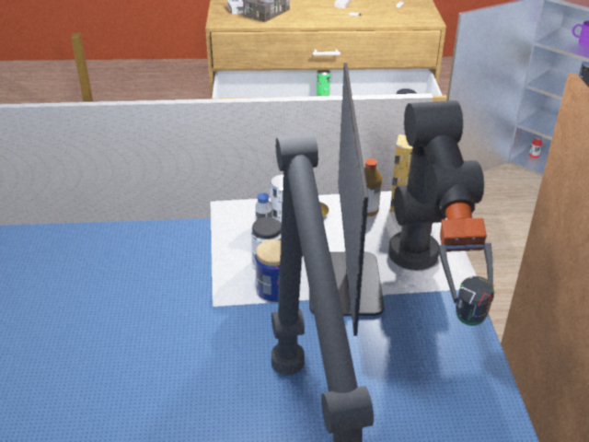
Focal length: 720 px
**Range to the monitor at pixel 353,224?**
about 1.41 m

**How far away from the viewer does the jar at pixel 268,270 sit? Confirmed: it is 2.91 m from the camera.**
2.91 m

